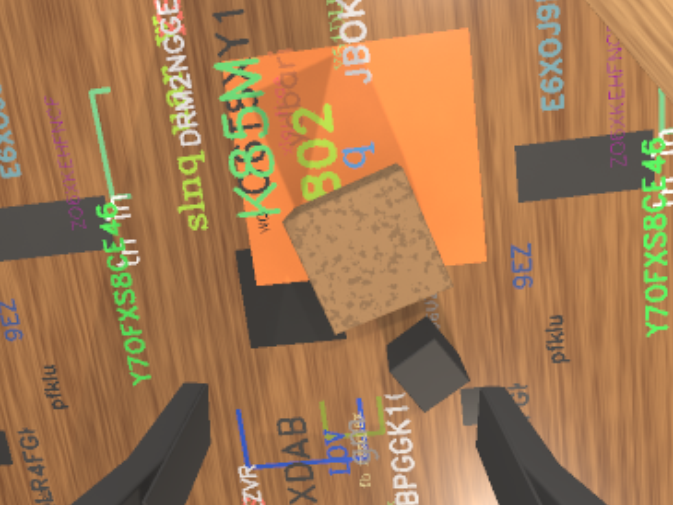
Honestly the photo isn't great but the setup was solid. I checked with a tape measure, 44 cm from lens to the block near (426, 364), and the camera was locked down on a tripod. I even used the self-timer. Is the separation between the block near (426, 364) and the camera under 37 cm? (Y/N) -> N
